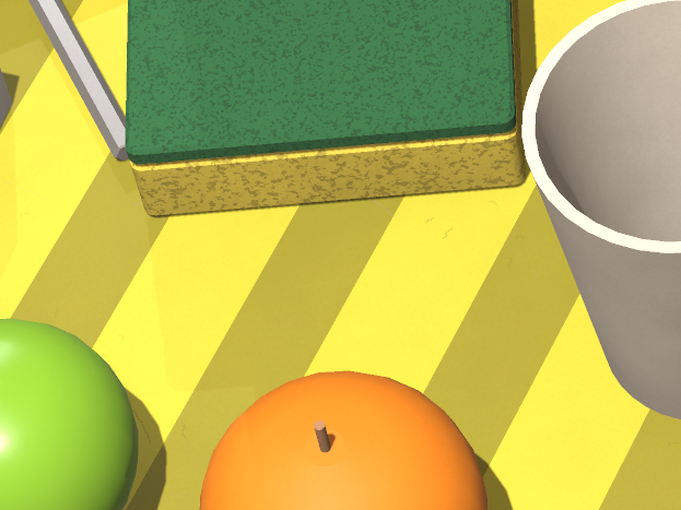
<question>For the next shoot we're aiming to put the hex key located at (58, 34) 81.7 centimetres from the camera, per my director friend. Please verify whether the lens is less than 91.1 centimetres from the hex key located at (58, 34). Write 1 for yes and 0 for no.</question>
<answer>0</answer>
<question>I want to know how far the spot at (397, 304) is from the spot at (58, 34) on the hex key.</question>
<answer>12.3 centimetres</answer>
